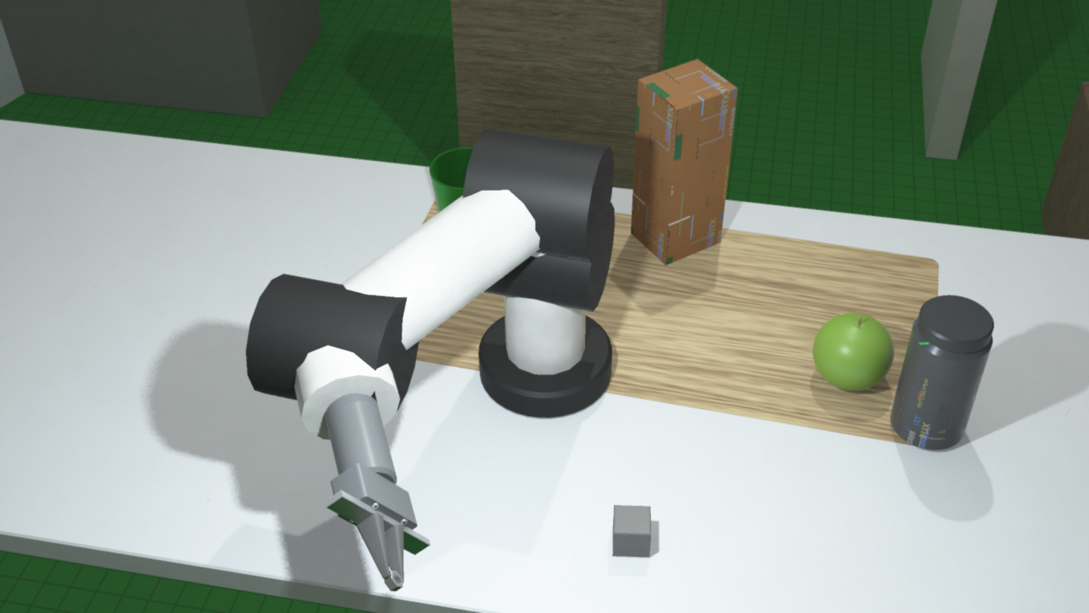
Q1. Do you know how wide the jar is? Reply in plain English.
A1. It measures about 2.7 in.

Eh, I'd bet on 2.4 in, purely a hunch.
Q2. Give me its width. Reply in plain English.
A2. 2.7 in or so.

